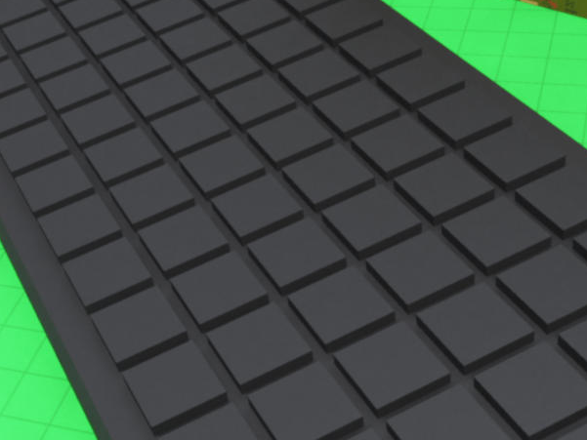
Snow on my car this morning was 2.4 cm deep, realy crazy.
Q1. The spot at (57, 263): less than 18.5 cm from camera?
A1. No.

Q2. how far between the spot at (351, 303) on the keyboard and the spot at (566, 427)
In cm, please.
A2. 4.8 cm.

